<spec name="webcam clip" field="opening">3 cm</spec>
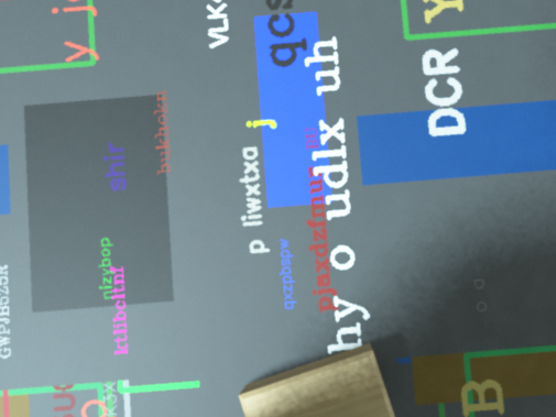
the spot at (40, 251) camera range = 18 cm
